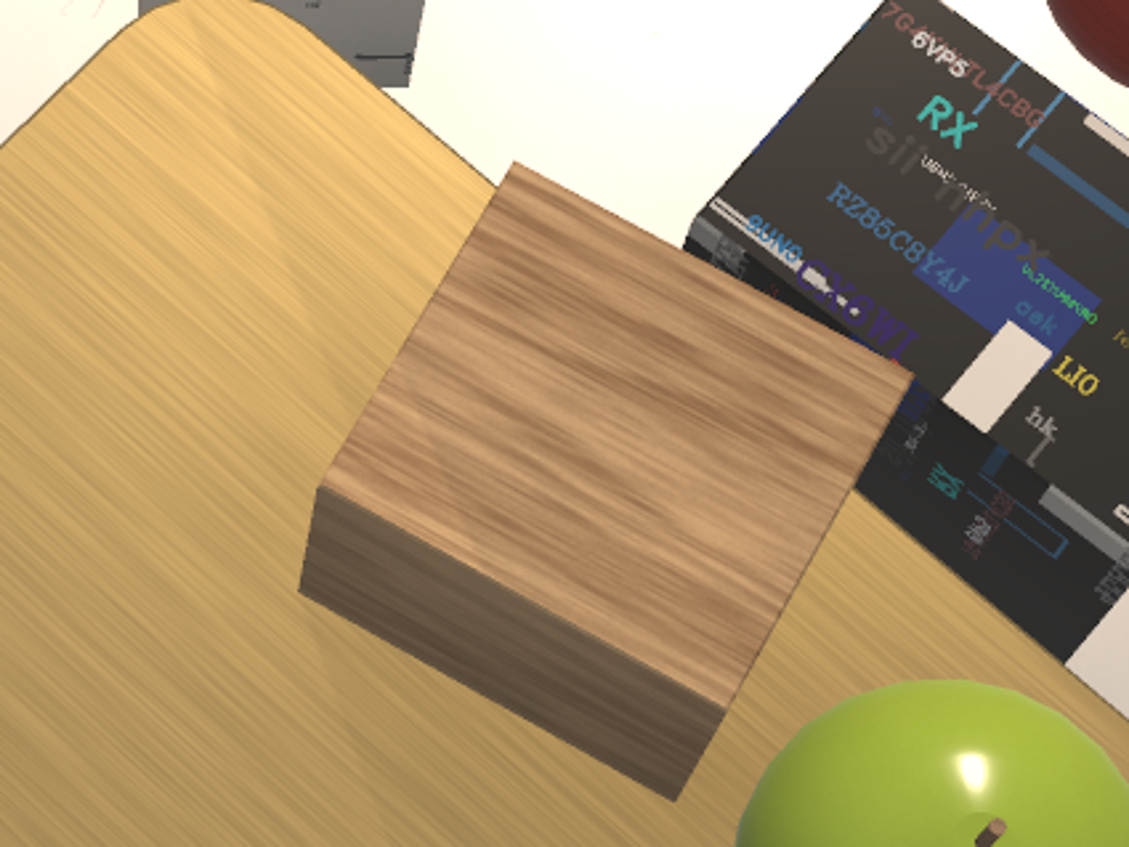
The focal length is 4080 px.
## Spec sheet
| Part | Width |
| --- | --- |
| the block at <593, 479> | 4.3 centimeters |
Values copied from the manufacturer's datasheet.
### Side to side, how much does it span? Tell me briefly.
Based on your figure, 4.3 centimeters.

